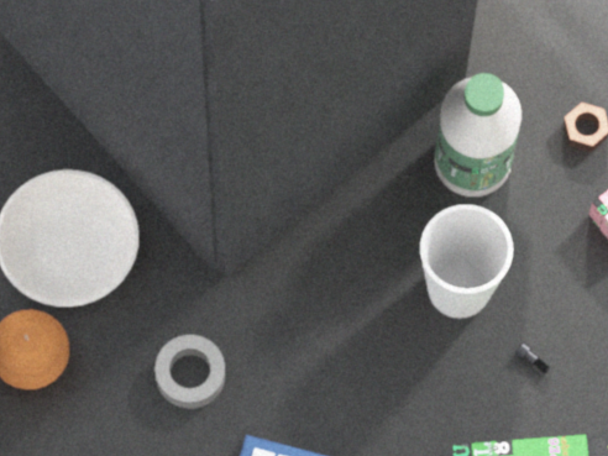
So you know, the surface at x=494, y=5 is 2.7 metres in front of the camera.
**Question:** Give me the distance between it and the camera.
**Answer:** The depth is 2.7 metres.

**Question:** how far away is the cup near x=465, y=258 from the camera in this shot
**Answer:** 2.63 metres.

